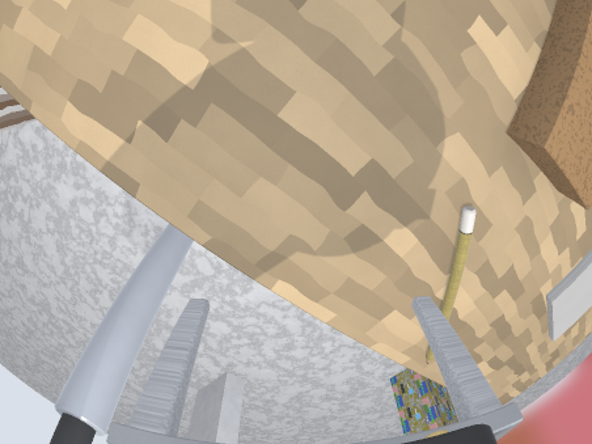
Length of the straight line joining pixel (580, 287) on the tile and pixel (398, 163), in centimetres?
Around 22.5 cm.
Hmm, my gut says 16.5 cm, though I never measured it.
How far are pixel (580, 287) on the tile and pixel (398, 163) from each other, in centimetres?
Close to 22.5 cm.
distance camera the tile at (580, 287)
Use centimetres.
Somewhere near 15.1 cm.
